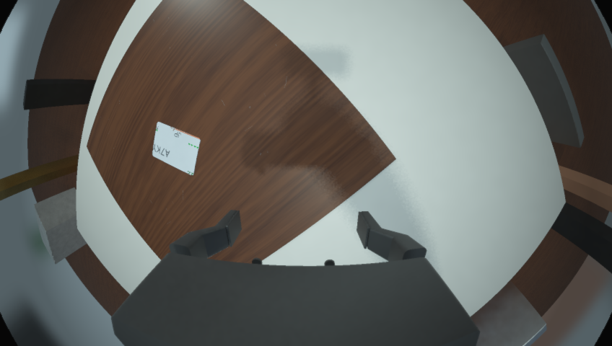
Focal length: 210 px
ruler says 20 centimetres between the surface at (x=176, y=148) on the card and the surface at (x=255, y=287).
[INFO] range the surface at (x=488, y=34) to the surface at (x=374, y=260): 29 centimetres
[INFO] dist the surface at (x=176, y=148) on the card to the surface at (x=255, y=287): 20 centimetres
